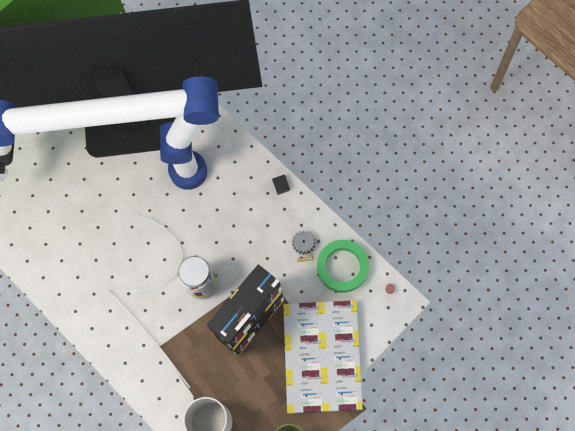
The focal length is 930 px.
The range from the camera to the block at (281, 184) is 2.06 m.
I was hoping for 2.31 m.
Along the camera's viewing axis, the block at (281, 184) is 2.06 m out.
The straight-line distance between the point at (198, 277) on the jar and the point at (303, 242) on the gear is 0.27 m.
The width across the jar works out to 0.07 m.
